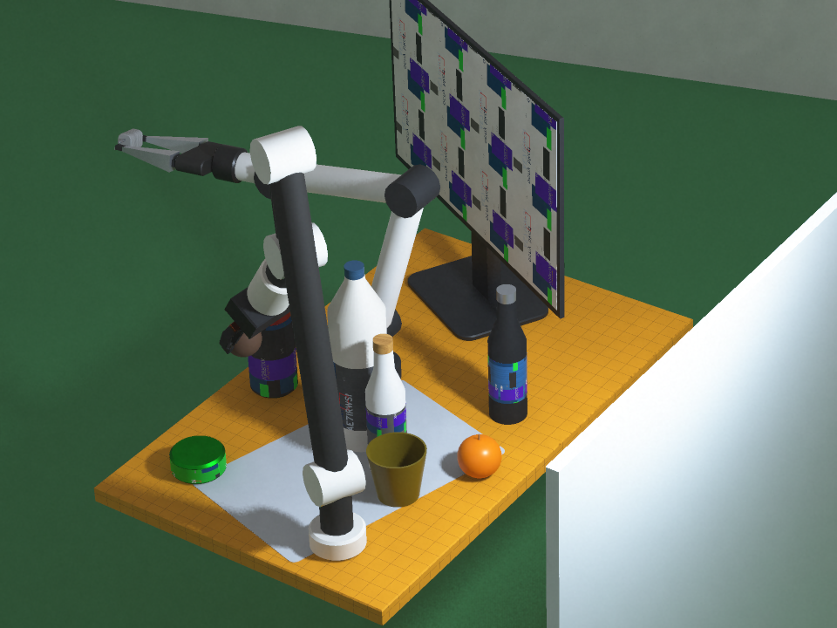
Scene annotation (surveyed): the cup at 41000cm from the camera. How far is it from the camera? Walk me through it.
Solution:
41000cm can't be right, so I'll go by the picture.
Actual span ≈ 11.3 cm
Opposite edges: (387, 505), (399, 431)
Span in the image = √((399 - 387)² + (505 - 431)²) = 75 px
Focal length ≈ 2630 px
Depth = focal length · actual span / span in the image = 2630 · 11.3 / 75 = 396.3 cm
